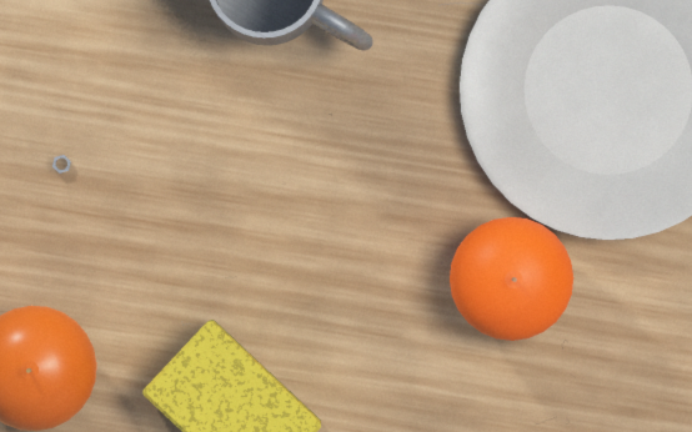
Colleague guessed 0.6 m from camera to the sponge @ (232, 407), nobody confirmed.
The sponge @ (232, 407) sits 2.4 m from the camera.
